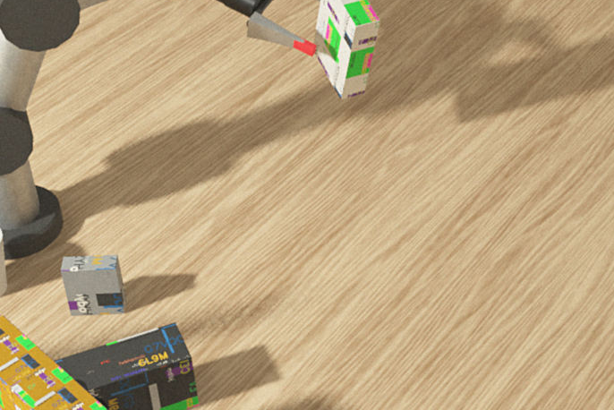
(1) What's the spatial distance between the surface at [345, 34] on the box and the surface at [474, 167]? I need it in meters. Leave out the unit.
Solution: 0.32
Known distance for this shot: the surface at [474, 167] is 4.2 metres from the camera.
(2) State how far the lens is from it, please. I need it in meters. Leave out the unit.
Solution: 4.2
